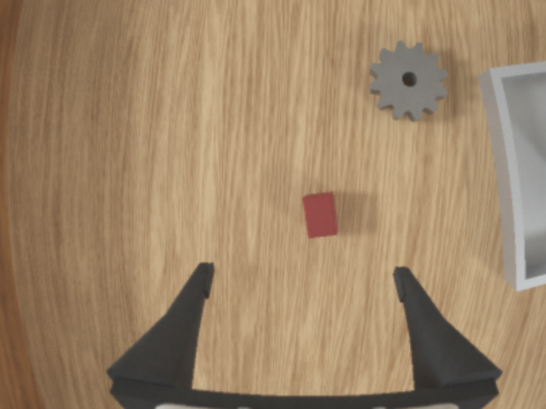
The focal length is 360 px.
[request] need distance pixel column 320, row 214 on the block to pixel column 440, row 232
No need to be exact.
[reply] 9 cm
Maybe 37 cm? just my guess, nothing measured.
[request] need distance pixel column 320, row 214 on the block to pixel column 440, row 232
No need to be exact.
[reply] 9 cm
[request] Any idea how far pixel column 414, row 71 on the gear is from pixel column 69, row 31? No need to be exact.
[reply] 34 cm
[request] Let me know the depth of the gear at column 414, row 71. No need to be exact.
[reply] 22 cm
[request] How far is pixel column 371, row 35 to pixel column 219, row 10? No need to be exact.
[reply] 13 cm
